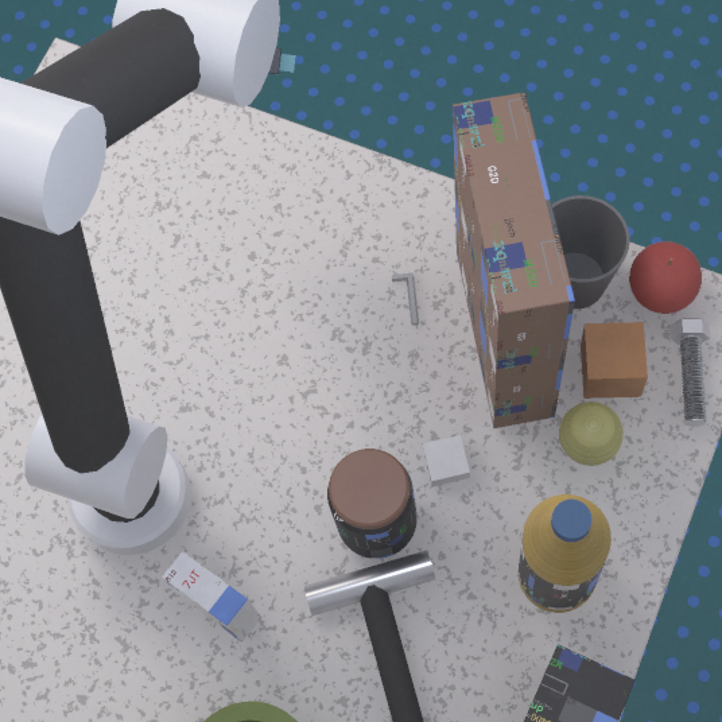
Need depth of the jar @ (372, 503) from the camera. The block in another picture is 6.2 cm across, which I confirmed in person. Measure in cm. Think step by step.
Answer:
Actual size ≈ 6.8 cm
Edge pixels: (333, 516), (412, 490)
Size in pixels = √((412 - 333)² + (516 - 490)²) = 83 px
Focal length ≈ 1440 px
Distance = focal length · actual size / size in pixels = 1440 · 6.8 / 83 = 118.0 cm
